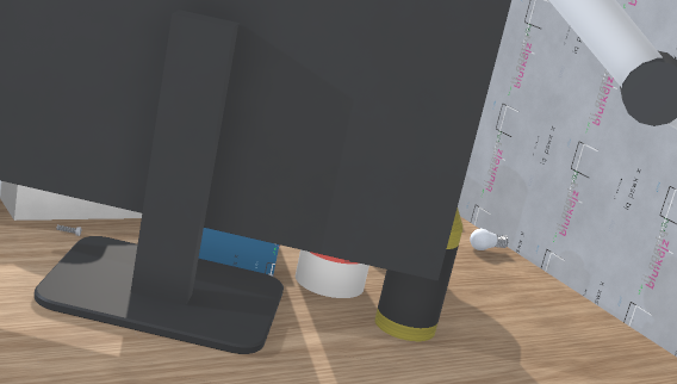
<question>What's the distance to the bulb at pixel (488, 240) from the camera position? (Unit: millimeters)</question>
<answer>1324 mm</answer>
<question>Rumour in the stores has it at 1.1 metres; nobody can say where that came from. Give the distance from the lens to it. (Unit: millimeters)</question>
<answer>1324 mm</answer>
